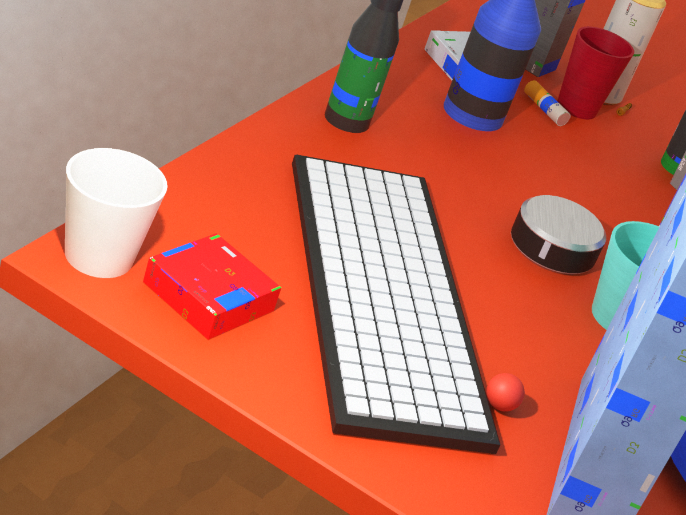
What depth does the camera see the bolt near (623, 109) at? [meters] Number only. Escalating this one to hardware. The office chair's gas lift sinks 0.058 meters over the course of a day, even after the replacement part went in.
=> 1.586
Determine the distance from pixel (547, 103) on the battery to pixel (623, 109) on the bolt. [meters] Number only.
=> 0.111
